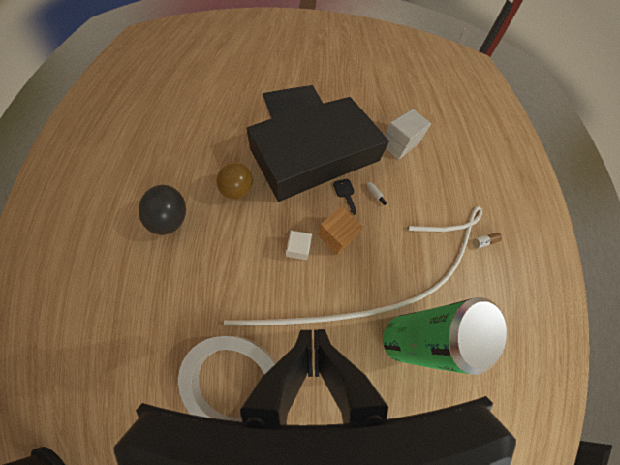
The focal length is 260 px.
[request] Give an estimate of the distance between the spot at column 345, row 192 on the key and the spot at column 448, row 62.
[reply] 50.9 cm
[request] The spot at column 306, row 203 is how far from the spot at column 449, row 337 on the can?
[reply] 21.7 cm
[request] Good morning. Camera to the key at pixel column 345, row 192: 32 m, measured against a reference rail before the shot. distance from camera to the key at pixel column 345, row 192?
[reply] That 32 m doesn't fit this picture. I'd estimate 31.7 cm.
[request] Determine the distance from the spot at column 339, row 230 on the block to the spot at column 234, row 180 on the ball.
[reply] 12.2 cm
